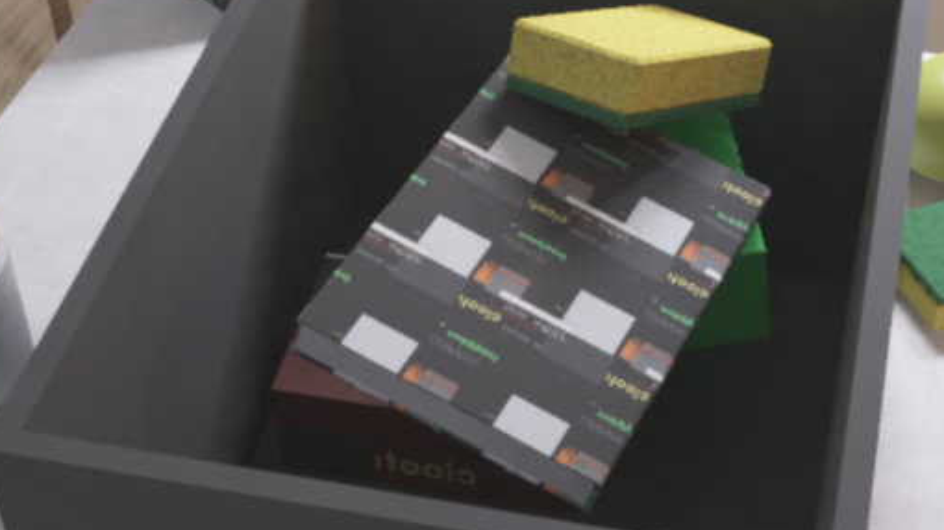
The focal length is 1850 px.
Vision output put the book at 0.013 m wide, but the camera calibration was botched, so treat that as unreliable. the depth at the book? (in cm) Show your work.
True size ≈ 13.2 cm
Opposite edges: (397, 196), (678, 353)
Size in pixels = √((678 − 397)² + (353 − 196)²) = 322 px
Depth = focal length × true size ÷ size in pixels = 1850 × 13.2 ÷ 322 = 75.8 cm
